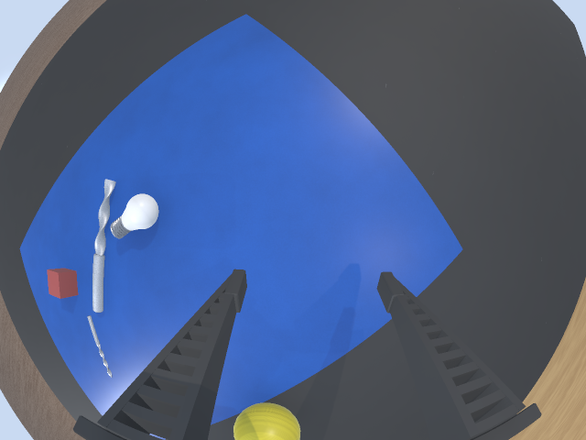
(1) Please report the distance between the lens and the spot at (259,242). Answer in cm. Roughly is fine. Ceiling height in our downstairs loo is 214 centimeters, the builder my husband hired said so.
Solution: 13 centimeters
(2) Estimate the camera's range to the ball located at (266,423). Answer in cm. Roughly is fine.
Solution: 9 centimeters
